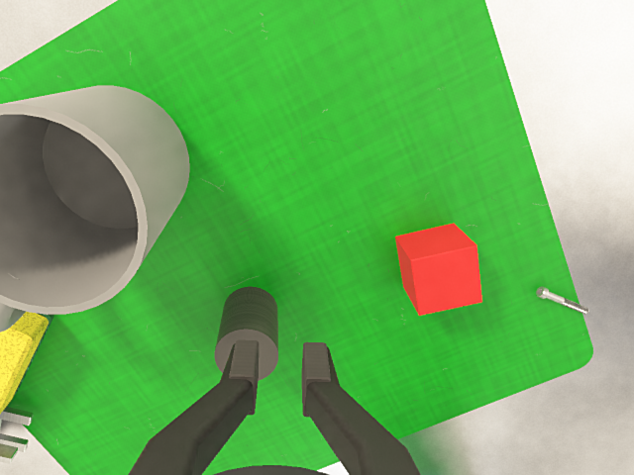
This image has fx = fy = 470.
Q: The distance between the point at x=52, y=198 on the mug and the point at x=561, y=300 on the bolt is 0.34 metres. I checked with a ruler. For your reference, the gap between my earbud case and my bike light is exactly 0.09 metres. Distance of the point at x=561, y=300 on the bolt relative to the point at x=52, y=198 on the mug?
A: 0.34 metres
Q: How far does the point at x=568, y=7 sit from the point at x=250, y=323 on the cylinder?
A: 0.25 metres
